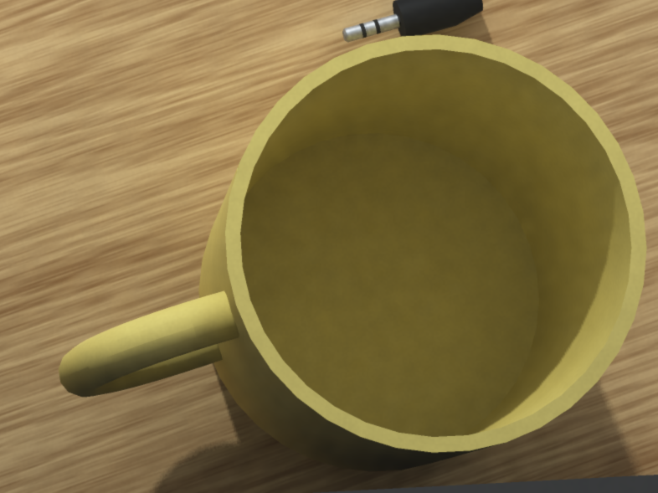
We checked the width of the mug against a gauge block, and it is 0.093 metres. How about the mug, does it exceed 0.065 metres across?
Yes.
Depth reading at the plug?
0.682 metres.
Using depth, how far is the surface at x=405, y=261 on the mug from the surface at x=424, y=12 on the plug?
0.071 metres.
